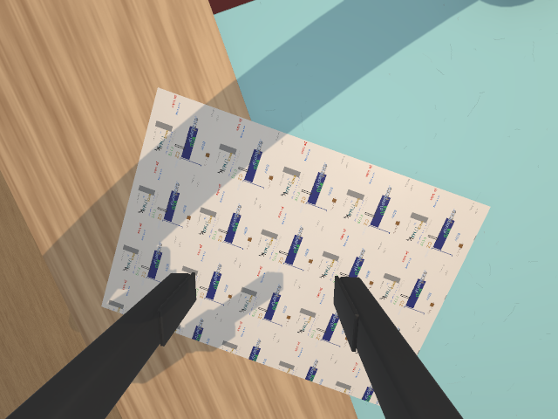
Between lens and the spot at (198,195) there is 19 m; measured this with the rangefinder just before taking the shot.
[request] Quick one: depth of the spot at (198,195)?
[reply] I think there's been a mix-up: it looks like 19.4 centimetres, not 19 m.
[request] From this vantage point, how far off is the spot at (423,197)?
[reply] Depth: 18.5 centimetres.
